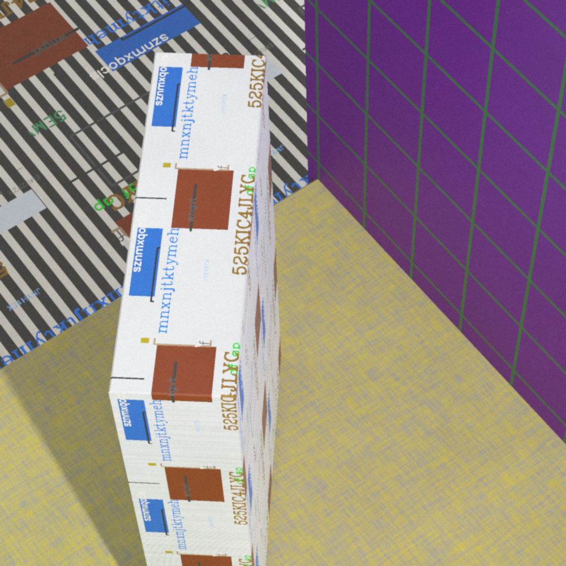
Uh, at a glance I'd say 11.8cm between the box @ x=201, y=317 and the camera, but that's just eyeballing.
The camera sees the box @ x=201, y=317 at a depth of 77cm.
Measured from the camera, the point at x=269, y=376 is 98.8cm away.
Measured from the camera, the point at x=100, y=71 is 237.2cm away.
